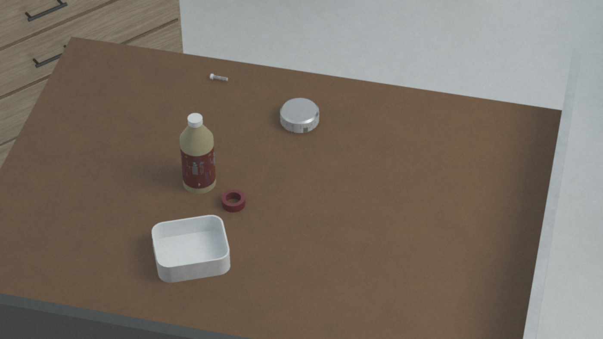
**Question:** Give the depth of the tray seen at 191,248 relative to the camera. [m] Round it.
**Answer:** 3.1 m

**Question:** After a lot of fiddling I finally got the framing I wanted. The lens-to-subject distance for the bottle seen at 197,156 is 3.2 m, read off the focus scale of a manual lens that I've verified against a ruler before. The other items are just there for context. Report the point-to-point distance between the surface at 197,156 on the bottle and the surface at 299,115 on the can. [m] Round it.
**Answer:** 0.3 m

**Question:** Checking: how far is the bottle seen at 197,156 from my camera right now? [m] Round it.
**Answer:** 3.2 m

